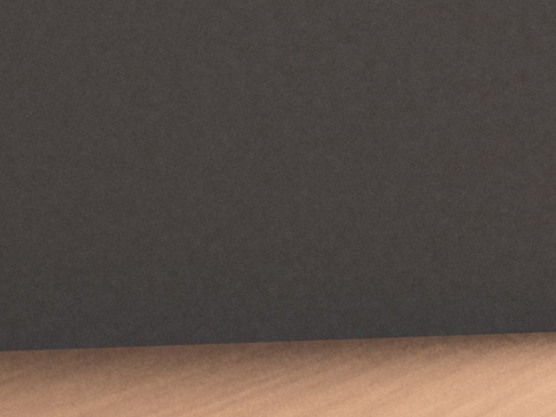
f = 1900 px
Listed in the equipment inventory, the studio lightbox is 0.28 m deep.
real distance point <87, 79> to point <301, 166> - 0.07 m.
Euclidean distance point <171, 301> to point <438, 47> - 0.11 m.
